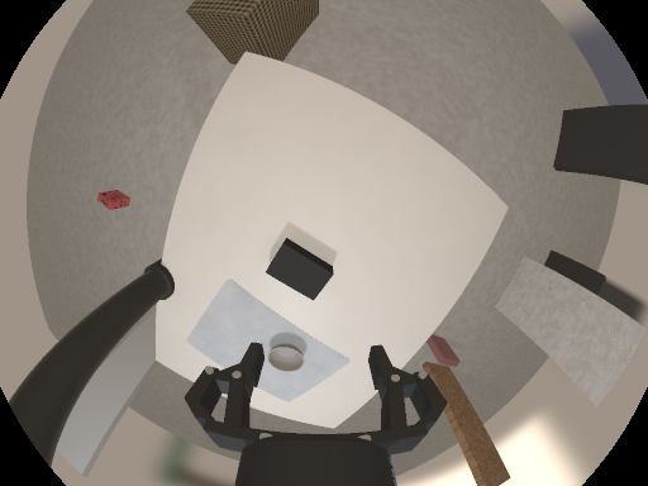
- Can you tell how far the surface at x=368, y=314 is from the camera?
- 0.455 m
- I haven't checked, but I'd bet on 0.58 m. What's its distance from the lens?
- 0.455 m
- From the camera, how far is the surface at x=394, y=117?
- 0.344 m
